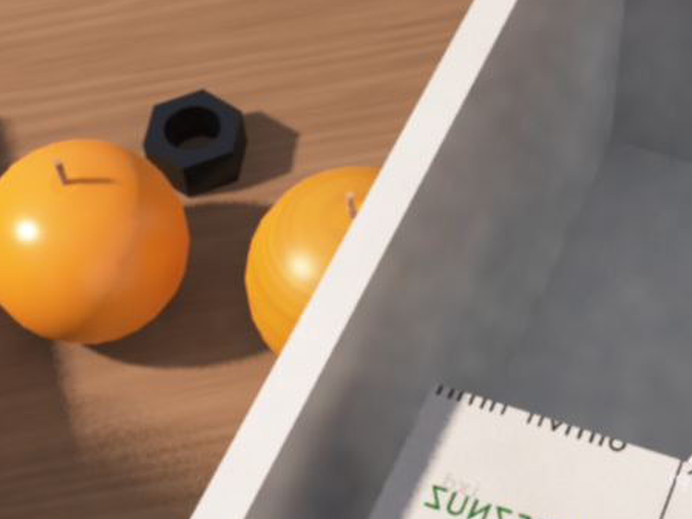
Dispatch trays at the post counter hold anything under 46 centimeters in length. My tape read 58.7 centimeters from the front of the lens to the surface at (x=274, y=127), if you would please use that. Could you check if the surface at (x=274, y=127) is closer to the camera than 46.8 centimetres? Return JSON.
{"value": false}
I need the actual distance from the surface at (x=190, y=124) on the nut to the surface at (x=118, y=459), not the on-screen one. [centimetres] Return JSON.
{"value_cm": 13.3}
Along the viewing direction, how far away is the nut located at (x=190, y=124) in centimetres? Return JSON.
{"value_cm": 58}
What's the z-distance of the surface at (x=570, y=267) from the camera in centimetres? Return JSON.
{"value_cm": 53.7}
